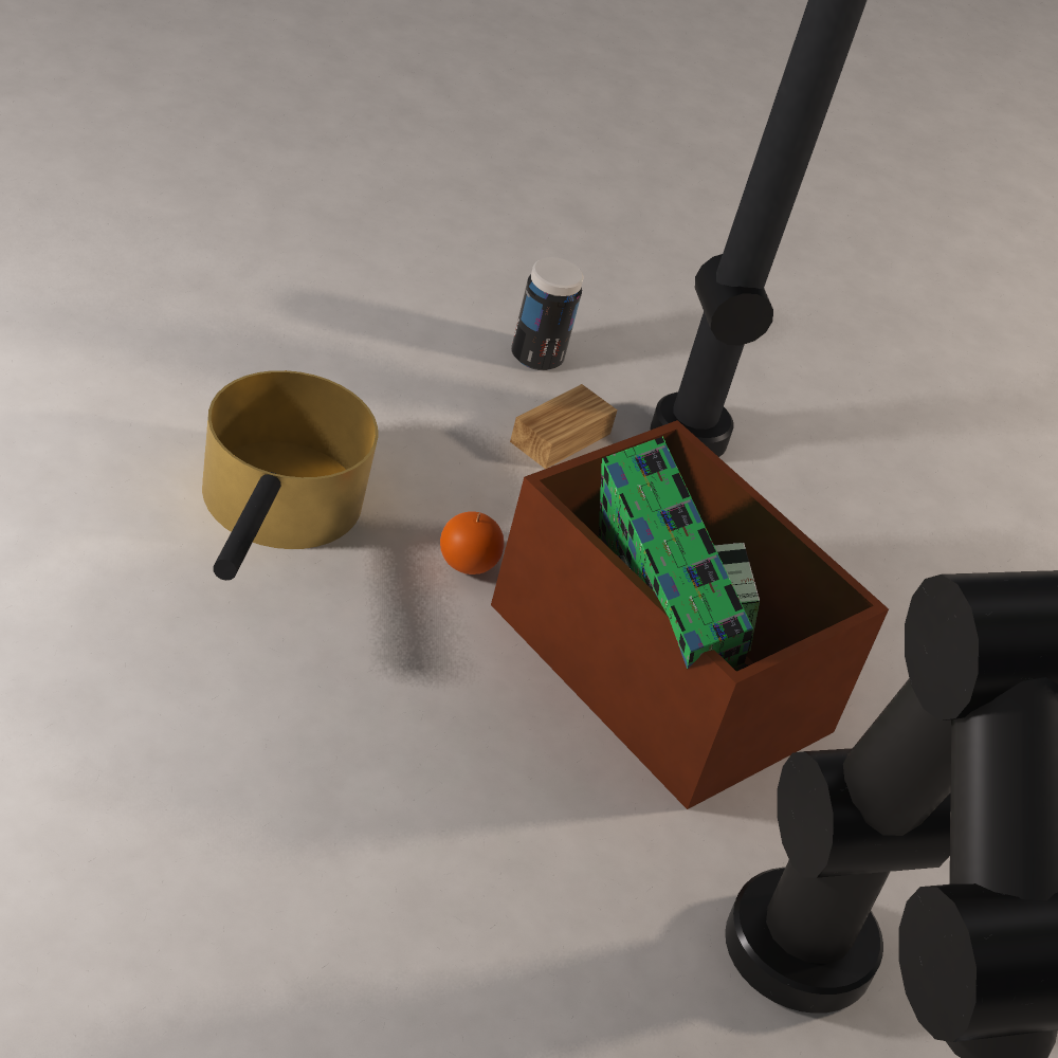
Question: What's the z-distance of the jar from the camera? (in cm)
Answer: 221

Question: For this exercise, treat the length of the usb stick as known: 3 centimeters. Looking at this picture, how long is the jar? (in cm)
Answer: 13

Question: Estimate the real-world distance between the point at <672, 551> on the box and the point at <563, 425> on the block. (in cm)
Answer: 43

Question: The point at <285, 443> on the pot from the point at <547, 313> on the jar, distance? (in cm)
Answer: 34

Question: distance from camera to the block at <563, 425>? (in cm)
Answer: 214

